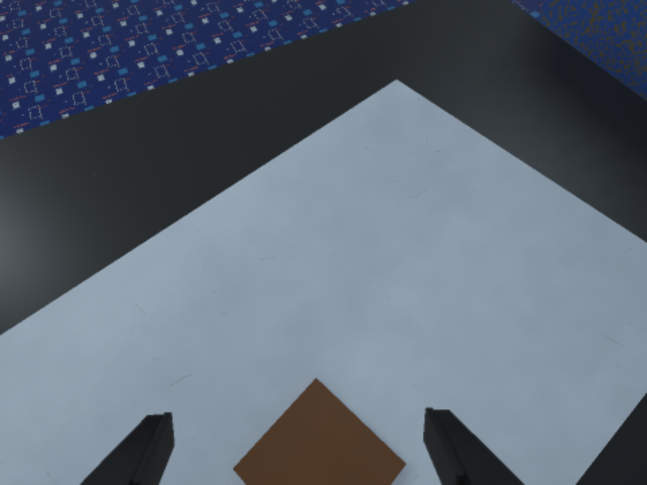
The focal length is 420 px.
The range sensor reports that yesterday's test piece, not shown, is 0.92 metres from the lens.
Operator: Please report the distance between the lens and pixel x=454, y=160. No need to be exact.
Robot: The camera is 0.34 metres from pixel x=454, y=160.
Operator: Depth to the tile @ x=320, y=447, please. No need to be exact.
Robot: The tile @ x=320, y=447 sits about 0.23 metres away.
